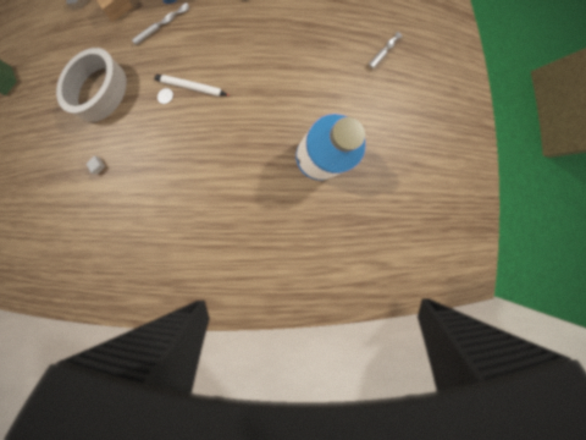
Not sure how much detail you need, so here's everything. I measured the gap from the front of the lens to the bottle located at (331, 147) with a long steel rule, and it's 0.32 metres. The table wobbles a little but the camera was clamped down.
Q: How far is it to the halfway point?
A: Going by the figure you gave, it's 0.16 metres.
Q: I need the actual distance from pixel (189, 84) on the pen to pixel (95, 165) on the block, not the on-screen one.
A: Straight line: 0.2 metres.
